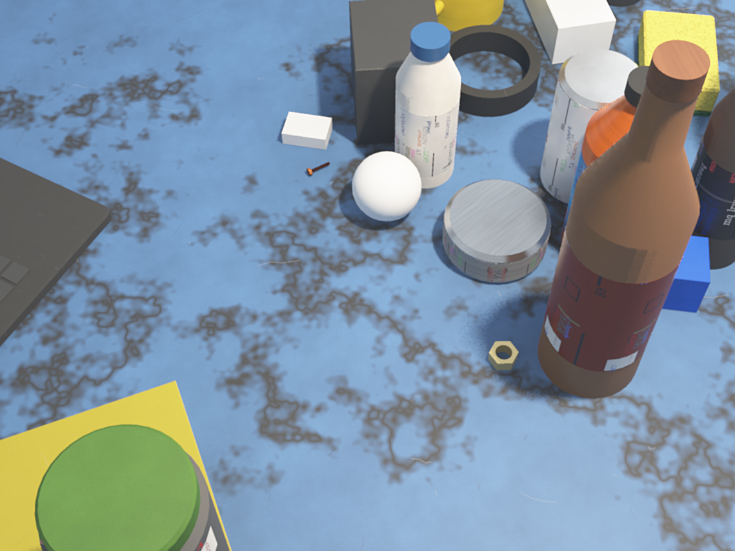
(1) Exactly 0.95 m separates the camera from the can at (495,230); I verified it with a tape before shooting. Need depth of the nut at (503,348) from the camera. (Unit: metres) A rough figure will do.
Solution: 0.92 m from the camera.
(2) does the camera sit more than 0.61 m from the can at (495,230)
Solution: Yes.
